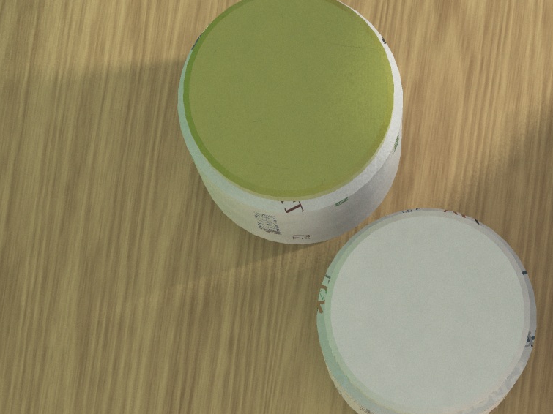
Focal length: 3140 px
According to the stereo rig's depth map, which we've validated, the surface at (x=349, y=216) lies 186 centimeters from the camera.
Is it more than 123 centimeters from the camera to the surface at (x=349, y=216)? Yes.
